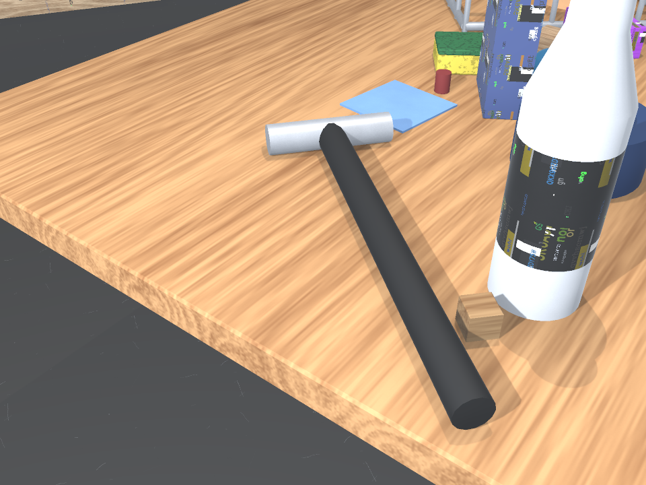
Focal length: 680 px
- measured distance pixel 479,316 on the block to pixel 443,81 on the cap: 35.5 centimetres.
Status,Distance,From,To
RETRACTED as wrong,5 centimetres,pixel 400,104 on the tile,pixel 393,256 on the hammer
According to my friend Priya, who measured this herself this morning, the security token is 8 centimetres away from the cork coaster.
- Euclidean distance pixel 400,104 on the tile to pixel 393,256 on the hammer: 27.5 centimetres.
